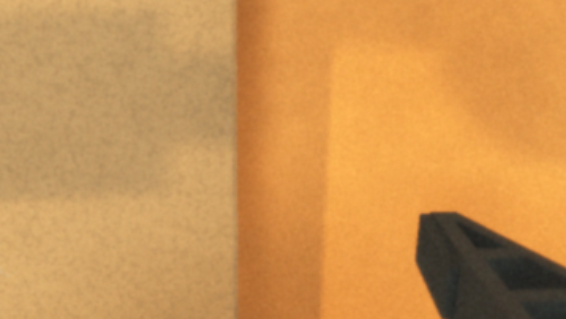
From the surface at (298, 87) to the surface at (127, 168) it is 4.3 centimeters.
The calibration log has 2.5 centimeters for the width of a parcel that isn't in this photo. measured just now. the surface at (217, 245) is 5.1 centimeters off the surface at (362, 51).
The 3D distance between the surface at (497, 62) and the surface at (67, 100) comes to 8.9 centimeters.
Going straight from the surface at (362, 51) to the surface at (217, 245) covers 5.1 centimeters.
